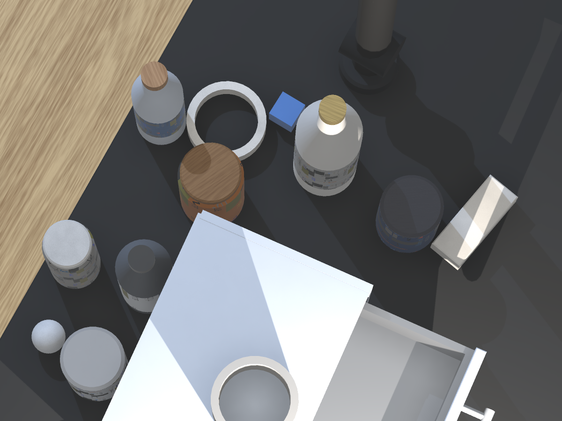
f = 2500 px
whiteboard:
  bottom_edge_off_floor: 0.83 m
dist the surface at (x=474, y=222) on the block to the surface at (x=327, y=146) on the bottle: 0.26 m.
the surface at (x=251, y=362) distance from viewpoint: 2.64 m.
